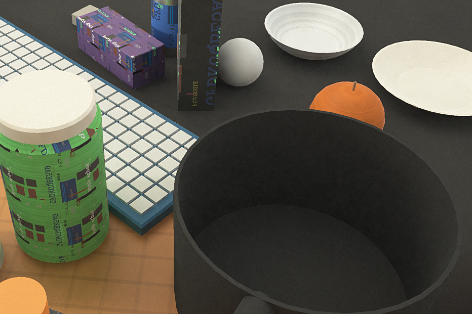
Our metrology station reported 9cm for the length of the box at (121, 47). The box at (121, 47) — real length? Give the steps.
True size ≈ 9.0 cm (as stated)
No estimate is needed, so the answer is 9.0 cm.
